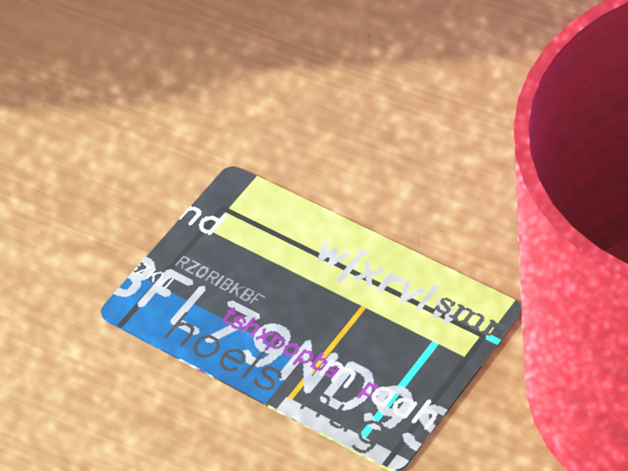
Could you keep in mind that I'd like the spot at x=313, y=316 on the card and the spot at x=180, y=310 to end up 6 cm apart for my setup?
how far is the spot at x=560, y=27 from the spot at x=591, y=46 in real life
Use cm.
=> Around 11 cm.
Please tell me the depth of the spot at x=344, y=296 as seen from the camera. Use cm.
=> Around 56.7 cm.
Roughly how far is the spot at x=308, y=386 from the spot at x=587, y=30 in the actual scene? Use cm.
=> Around 10.9 cm.
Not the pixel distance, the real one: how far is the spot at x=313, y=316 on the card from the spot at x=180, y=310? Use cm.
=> Around 3.2 cm.
